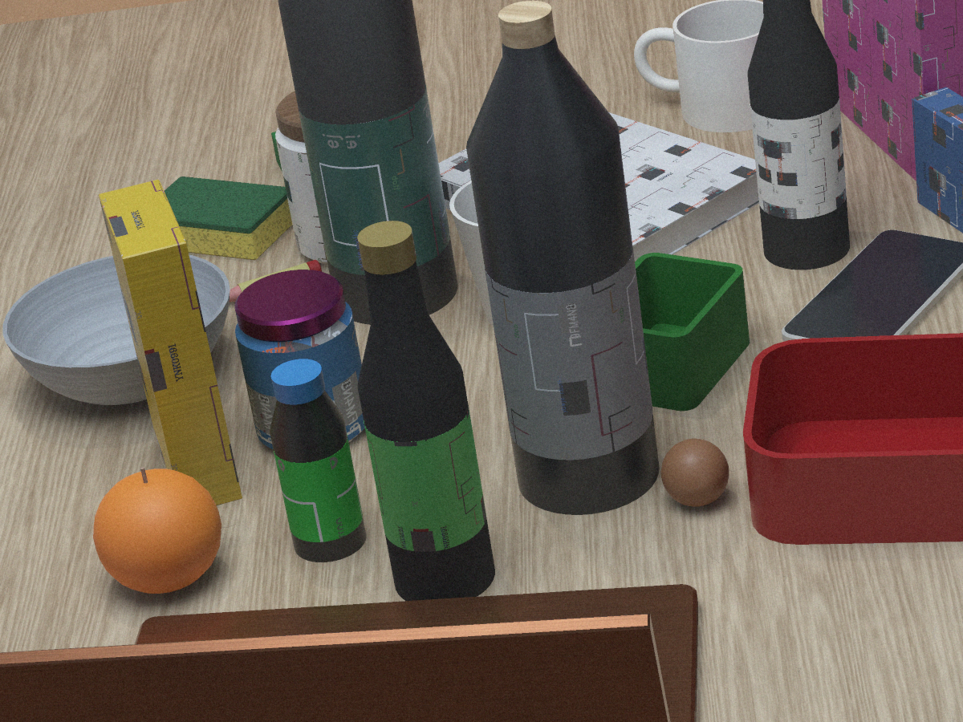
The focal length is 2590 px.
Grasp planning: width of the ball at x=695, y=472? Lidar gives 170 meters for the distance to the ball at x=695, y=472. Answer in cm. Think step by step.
170 meters can't be right, so I'll go by the picture.
Distance from the camera ≈ 154.1 cm
Opposite edges: (664, 457), (725, 487)
Size in pixels = √((725 − 664)² + (487 − 457)²) = 68 px
Actual size = distance from the camera × size in pixels ÷ focal length = 154.1 × 68 ÷ 2590 = 4.0 cm
